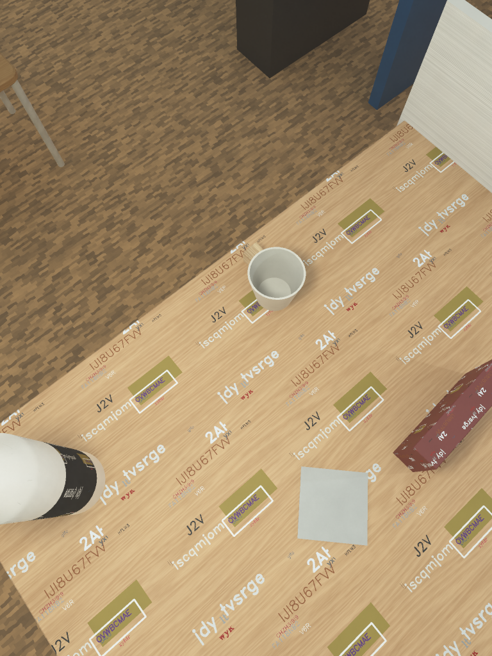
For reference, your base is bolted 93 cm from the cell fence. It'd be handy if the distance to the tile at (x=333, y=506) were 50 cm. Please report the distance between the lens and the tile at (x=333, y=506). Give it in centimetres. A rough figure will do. 67
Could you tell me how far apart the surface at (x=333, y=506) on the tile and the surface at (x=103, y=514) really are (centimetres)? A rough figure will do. 33
